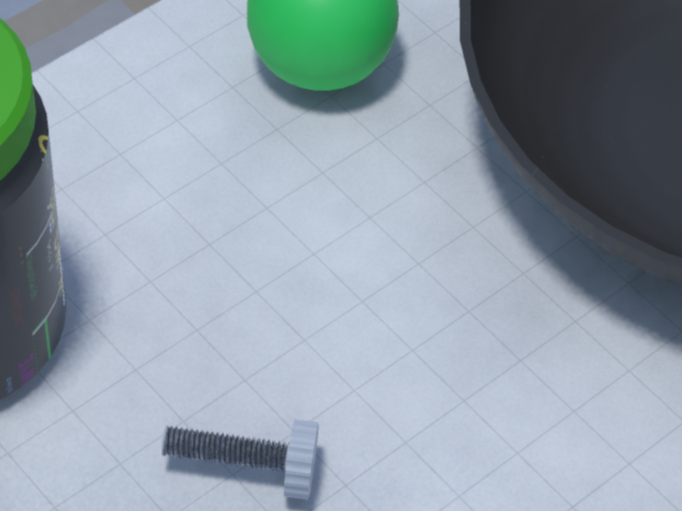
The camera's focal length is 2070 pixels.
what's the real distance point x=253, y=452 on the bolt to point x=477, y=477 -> 58 mm
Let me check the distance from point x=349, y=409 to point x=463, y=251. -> 60 mm
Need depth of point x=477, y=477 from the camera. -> 519 mm
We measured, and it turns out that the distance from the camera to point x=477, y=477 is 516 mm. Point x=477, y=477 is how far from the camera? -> 516 mm
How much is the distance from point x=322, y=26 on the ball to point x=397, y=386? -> 101 mm
